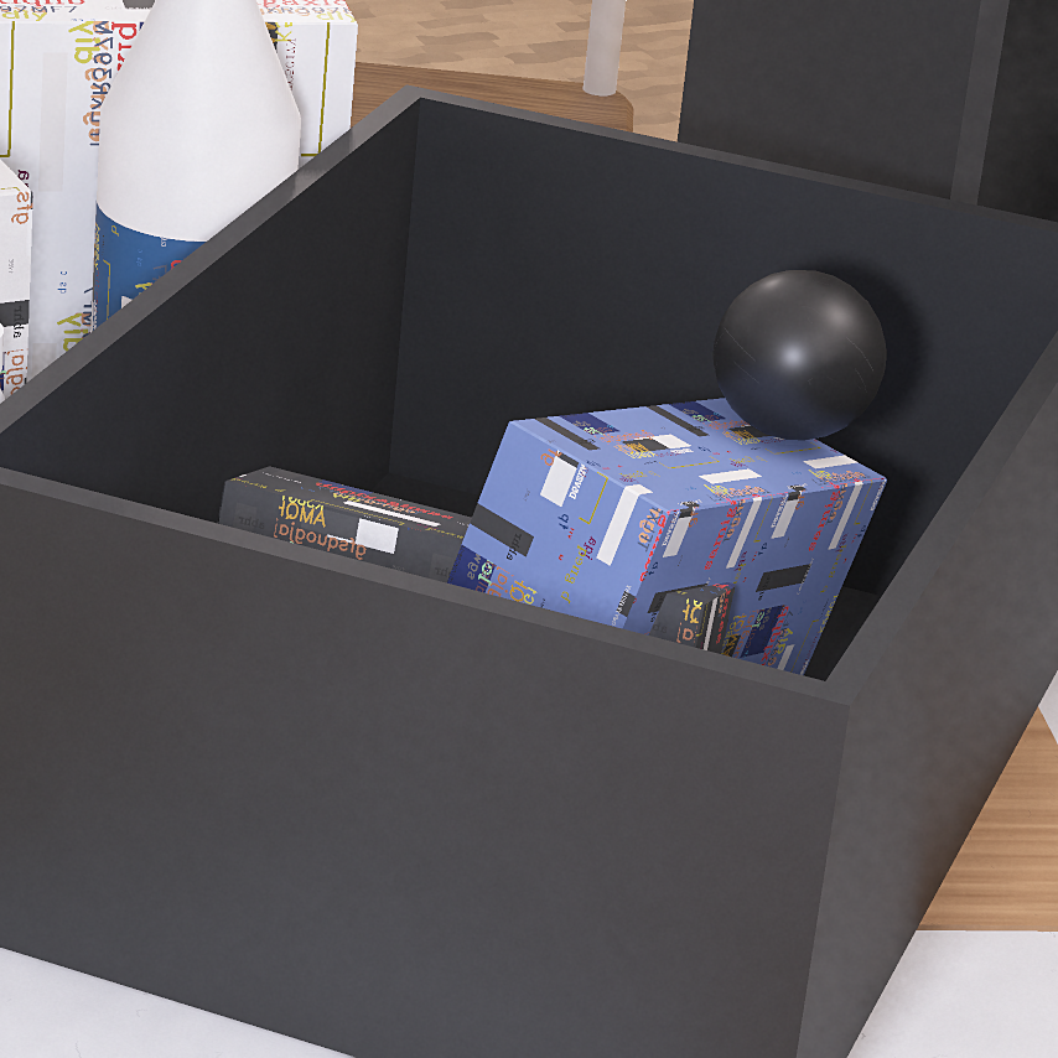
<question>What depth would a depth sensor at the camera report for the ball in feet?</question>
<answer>4.3 feet</answer>
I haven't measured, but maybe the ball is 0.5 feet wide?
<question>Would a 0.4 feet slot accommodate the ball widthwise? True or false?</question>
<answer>true</answer>
